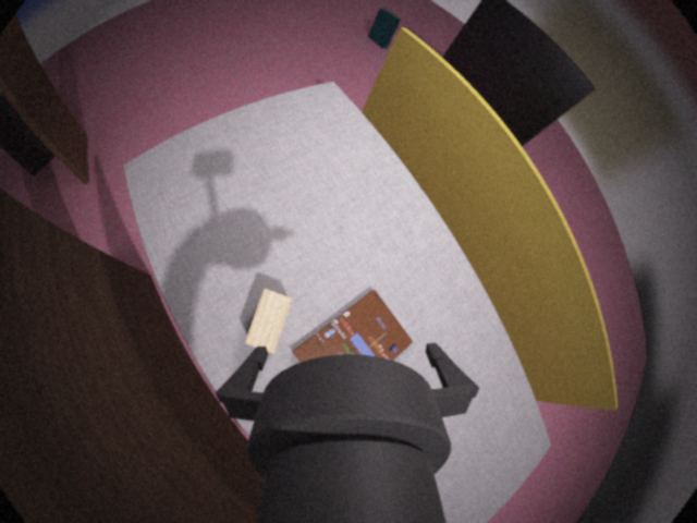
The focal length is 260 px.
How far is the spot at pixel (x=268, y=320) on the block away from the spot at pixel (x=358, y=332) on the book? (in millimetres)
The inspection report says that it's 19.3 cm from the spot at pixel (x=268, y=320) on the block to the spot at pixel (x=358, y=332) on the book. 193 mm.
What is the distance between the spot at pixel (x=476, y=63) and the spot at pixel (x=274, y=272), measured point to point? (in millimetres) 1847 mm.
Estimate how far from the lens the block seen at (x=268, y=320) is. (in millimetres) 424 mm.
